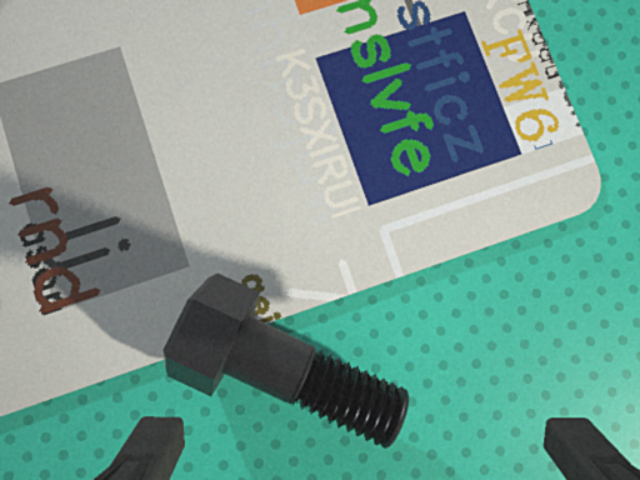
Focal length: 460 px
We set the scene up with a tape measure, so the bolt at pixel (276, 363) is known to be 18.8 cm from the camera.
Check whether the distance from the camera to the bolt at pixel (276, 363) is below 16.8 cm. No
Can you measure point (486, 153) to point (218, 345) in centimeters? Straight line: 16.3 cm.
